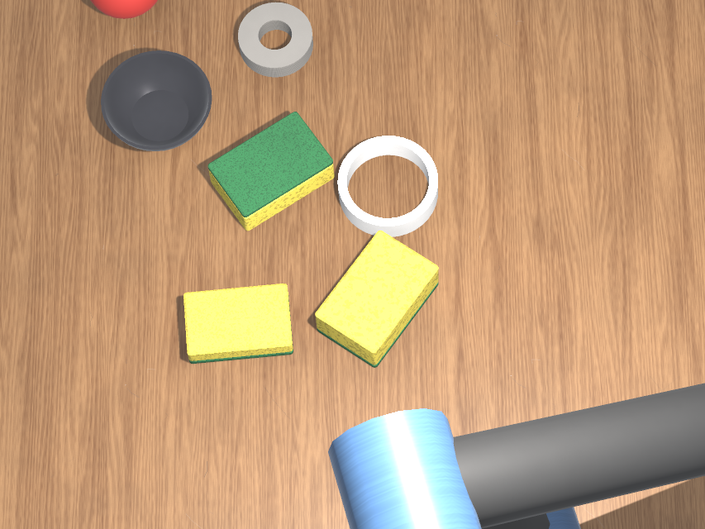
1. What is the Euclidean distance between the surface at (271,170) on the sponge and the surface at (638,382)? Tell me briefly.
About 0.39 meters, straight-line.
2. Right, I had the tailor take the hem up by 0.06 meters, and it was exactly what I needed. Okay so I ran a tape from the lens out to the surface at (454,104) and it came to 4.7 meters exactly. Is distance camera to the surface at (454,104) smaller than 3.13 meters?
No.
